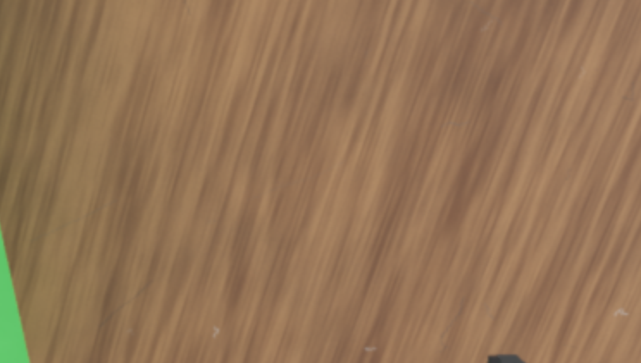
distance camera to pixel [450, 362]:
41.9 cm
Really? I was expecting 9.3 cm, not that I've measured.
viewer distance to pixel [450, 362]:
41.9 cm
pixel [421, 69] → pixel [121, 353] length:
15 cm
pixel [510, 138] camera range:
38.7 cm
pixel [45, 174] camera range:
38 cm
